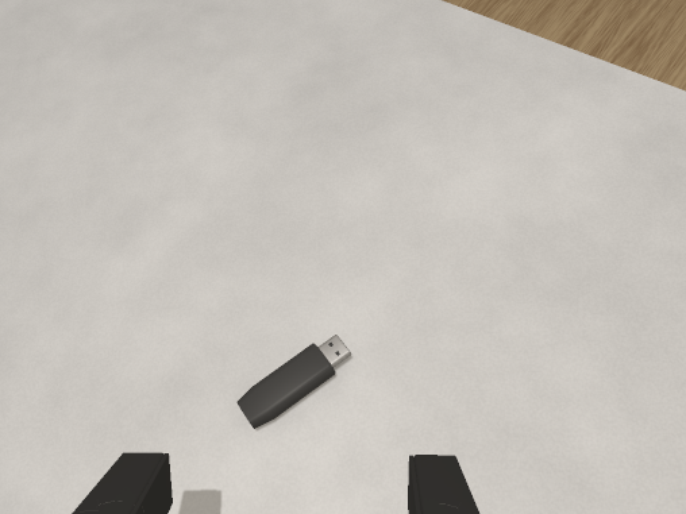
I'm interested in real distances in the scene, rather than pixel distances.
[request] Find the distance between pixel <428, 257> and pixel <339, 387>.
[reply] ~51 millimetres
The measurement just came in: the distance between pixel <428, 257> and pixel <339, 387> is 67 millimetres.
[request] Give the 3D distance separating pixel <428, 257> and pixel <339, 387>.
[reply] 67 millimetres
